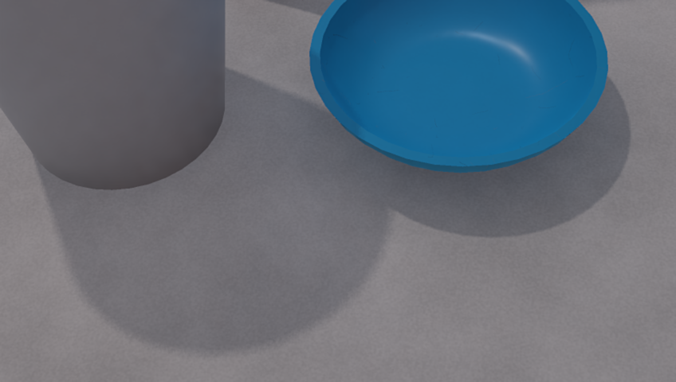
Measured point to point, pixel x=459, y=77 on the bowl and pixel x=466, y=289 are 71 millimeters apart.
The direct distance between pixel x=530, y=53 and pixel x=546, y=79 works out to 11 millimeters.
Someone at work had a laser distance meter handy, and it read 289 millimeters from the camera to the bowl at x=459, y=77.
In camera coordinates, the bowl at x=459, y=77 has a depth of 289 millimeters.
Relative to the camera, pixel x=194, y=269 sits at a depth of 256 millimeters.
